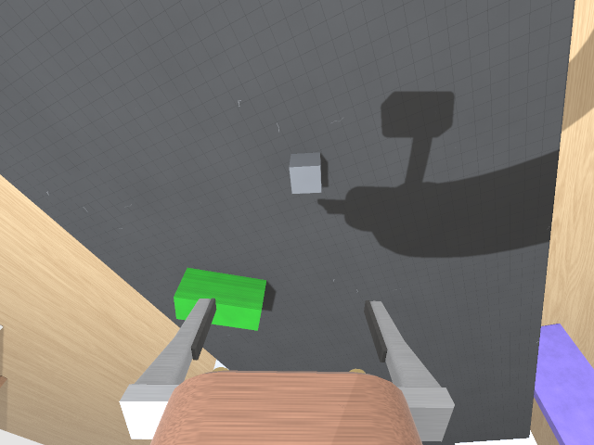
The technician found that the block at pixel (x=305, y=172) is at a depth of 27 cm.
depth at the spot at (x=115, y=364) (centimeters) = 212.9
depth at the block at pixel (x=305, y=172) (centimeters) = 27
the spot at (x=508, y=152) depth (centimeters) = 27.8
